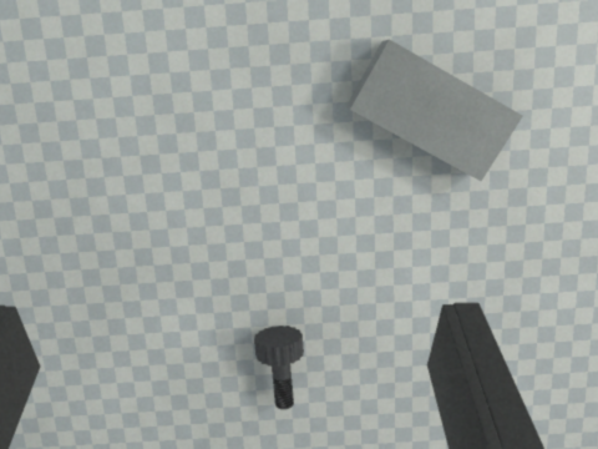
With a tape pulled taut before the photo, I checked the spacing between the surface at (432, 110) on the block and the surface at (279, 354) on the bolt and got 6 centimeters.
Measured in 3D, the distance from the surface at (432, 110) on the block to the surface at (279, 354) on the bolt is 6 centimeters.
